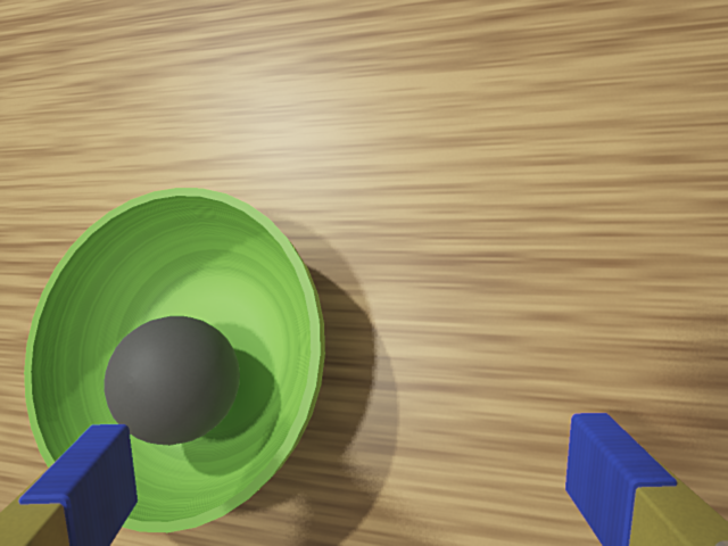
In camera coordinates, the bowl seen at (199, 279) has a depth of 7.8 in.
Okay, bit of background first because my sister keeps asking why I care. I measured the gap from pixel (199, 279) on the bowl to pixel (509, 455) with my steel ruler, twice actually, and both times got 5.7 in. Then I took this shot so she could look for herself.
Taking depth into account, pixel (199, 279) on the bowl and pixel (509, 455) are 5.7 in apart.
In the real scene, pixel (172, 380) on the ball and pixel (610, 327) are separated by 6 in, point to point.
